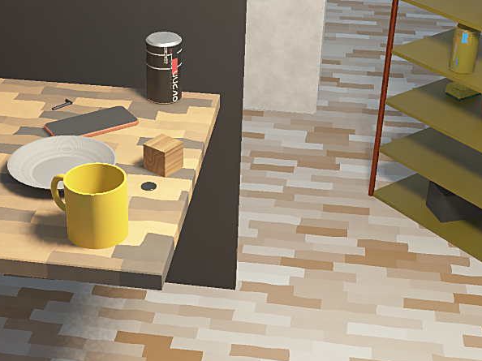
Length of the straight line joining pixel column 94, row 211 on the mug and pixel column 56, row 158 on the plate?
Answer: around 0.28 m
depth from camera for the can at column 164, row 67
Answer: around 1.66 m
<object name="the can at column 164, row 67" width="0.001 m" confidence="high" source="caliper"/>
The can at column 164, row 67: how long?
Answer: around 0.13 m
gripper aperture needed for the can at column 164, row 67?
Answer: That 0.001 m doesn't fit this picture. I'd estimate 0.06 m.
